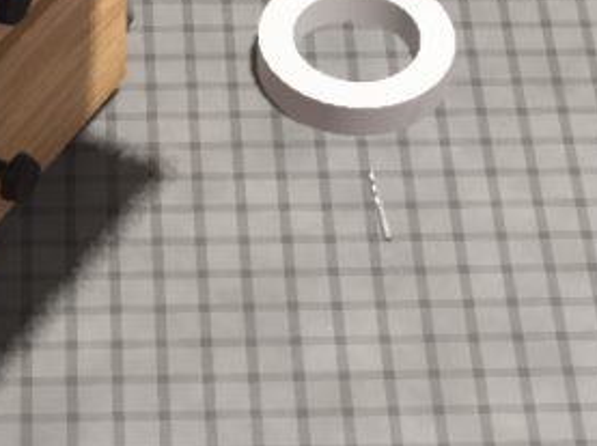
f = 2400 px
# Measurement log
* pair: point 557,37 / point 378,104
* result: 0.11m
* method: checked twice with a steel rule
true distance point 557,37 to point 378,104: 0.11m
